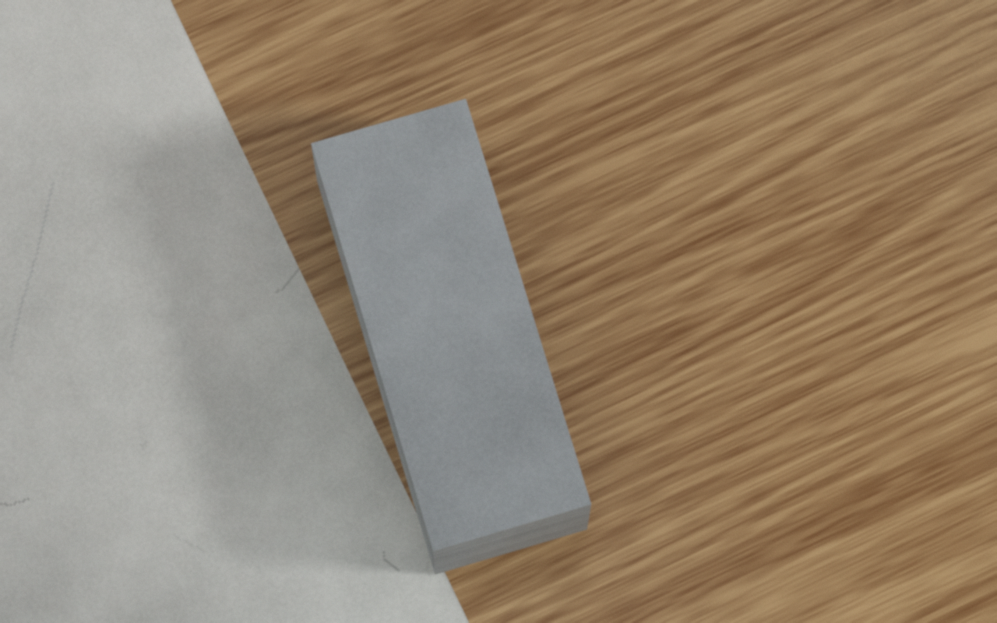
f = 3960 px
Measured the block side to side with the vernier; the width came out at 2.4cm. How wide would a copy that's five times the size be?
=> 12cm.
